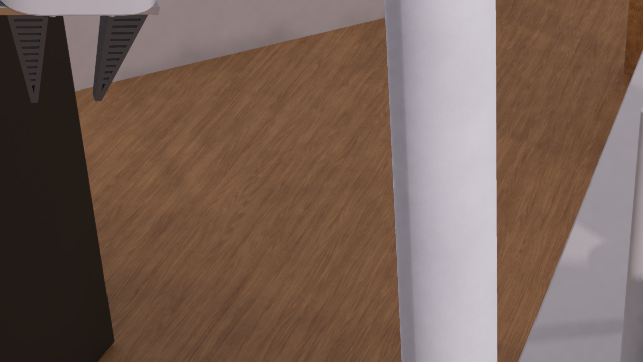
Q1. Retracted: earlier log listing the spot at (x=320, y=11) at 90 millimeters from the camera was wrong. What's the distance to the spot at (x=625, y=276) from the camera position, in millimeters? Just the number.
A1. 1295

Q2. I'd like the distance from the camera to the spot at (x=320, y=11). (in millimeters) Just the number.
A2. 3886

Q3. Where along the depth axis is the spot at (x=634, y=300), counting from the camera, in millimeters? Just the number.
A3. 1095

